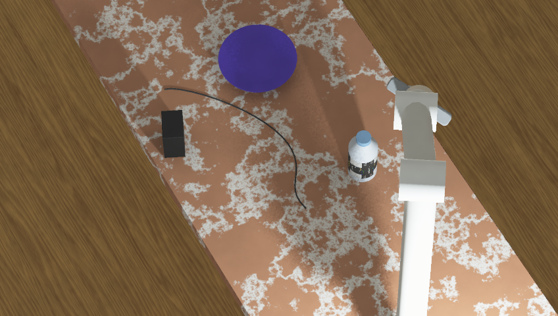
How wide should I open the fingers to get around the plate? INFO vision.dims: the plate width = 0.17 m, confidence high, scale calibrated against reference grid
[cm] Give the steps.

True size ~ 17.0 cm, as given
There's nothing to calculate: the width is 17.0 cm.
